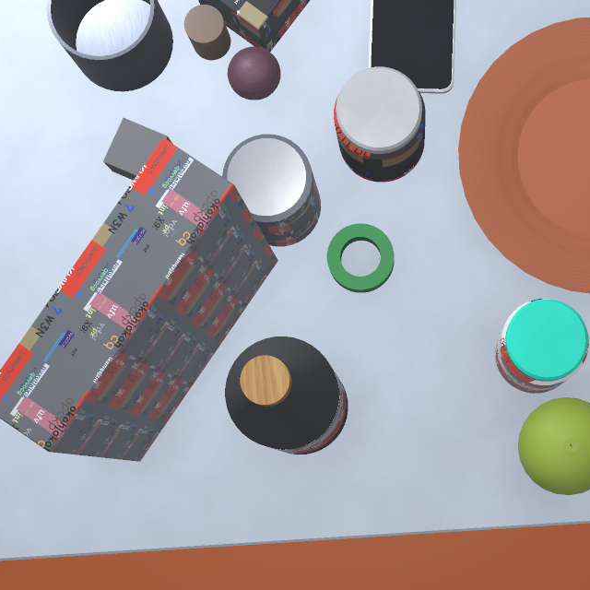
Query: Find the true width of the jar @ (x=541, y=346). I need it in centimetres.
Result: 6.2
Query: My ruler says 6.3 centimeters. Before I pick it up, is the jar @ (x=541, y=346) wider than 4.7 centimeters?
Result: Yes
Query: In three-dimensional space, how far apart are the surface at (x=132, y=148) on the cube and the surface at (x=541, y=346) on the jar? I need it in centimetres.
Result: 36.7
